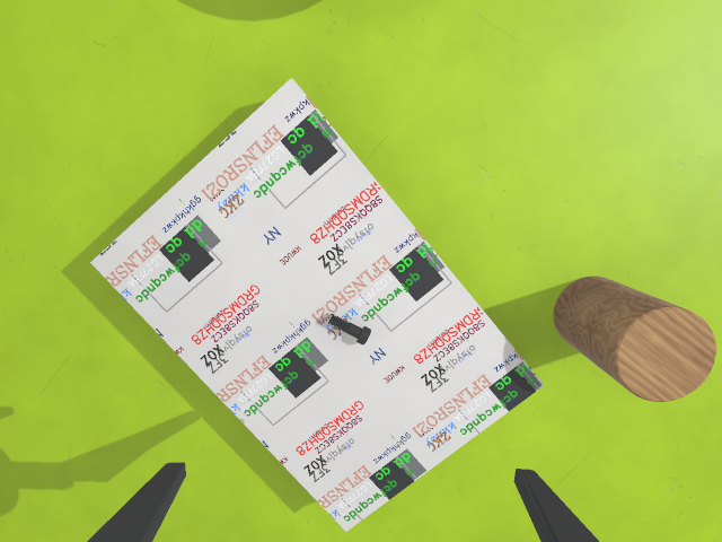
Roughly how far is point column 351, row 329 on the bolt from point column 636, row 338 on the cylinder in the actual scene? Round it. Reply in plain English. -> Measured point to point, point column 351, row 329 on the bolt and point column 636, row 338 on the cylinder are 5 inches apart.
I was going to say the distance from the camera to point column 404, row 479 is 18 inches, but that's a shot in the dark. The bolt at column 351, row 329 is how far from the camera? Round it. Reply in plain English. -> The bolt at column 351, row 329 has a depth from the camera of 9 inches.
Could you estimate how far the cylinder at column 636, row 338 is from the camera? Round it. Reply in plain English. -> Seen from the camera, the cylinder at column 636, row 338 lies at a depth of 8 inches.
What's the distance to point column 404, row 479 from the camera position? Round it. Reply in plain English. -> The range from the camera to point column 404, row 479 is 10 inches.
